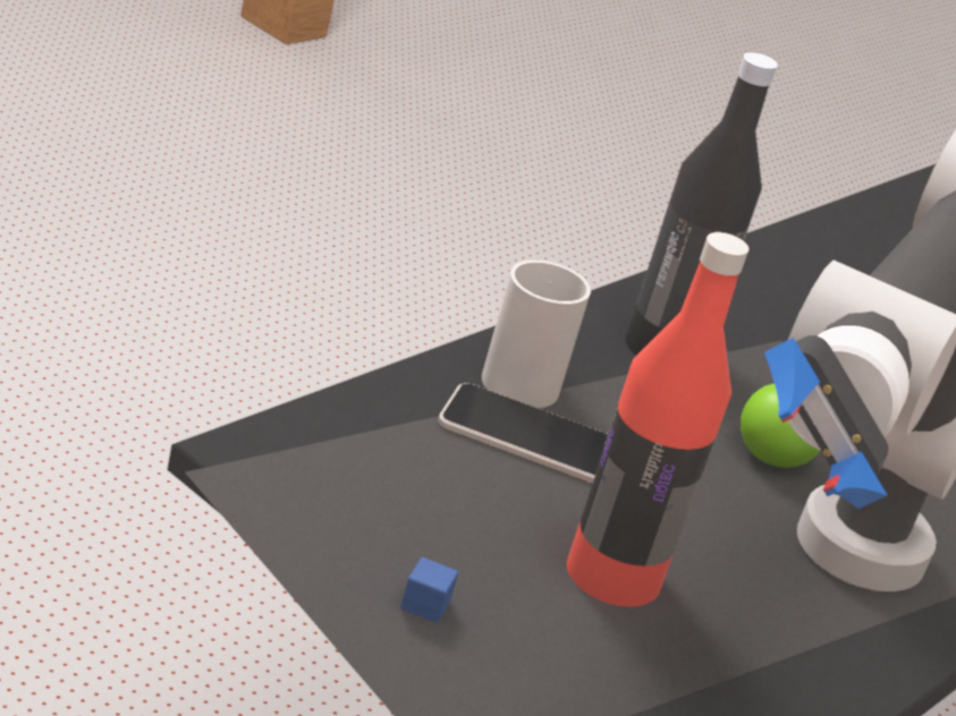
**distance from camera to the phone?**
around 5.3 ft

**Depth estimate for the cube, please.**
around 4.6 ft

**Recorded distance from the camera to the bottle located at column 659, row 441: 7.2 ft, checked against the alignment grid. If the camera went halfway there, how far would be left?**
3.6 ft

